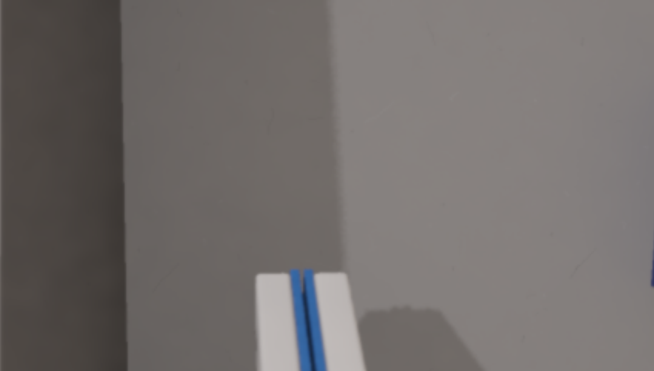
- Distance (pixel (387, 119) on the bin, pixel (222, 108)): 0.027 m
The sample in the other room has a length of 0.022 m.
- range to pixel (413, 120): 0.137 m
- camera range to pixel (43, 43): 0.097 m
